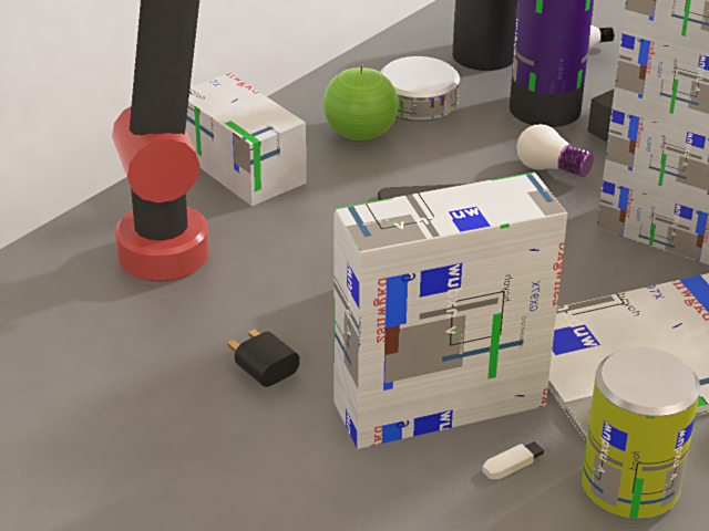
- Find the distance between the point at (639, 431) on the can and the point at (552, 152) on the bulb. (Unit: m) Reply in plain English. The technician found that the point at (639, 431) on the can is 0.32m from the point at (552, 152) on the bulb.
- 0.32m
